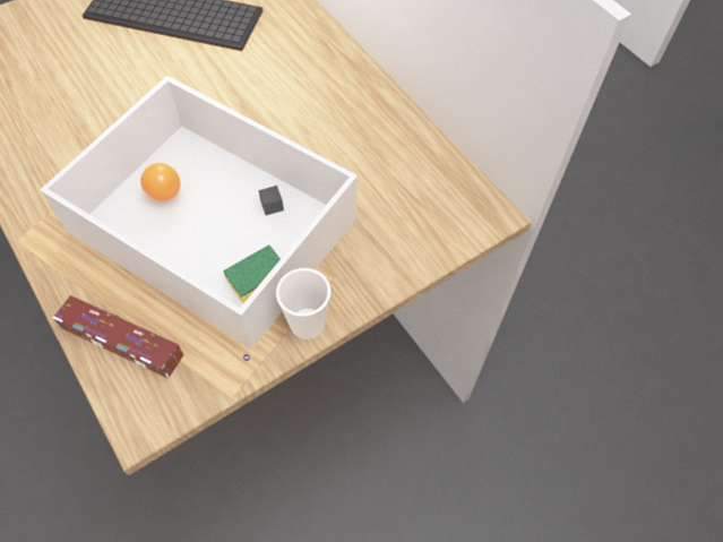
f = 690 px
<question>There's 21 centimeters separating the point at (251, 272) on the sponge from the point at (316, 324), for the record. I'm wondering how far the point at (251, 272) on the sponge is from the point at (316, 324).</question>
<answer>I'll go with the given 21 centimeters.</answer>
